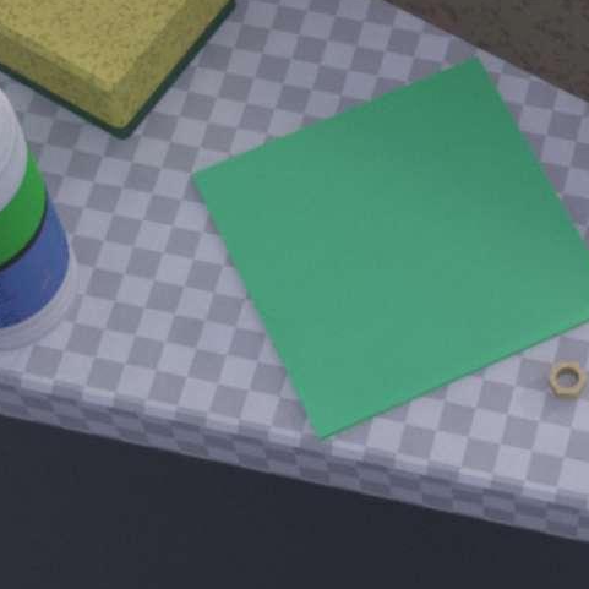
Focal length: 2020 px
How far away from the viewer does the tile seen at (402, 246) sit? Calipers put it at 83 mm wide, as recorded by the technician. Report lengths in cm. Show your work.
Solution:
Physical span: about 8.3 cm (as stated)
Edges: (256, 307), (546, 178)
Span in pixels = sqrt((546 - 256)^2 + (307 - 178)^2) = 317 px
Distance from the camera = focal length * physical span / span in pixels = 2020 * 8.3 / 317 = 52.9 cm
